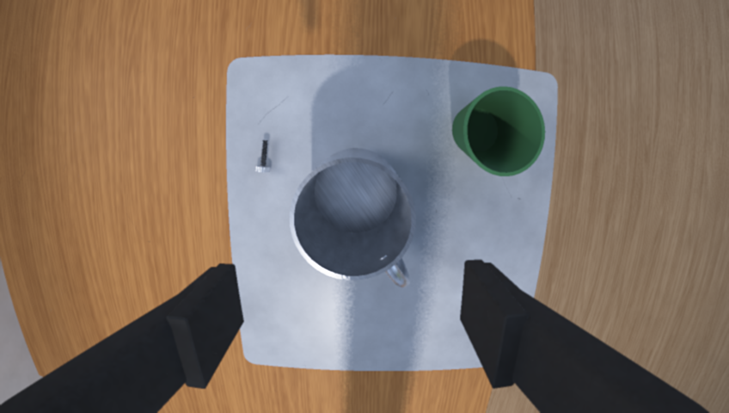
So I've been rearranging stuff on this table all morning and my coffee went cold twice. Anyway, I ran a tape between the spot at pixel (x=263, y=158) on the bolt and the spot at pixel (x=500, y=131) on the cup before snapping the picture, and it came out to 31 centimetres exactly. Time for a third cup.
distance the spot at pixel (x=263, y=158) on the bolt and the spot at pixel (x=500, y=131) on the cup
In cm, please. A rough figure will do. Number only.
31
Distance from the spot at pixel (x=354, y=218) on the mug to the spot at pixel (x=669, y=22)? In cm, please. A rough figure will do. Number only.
209
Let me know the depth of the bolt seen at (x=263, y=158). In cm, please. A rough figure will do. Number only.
45
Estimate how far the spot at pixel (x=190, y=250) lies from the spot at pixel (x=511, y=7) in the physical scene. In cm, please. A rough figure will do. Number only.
58
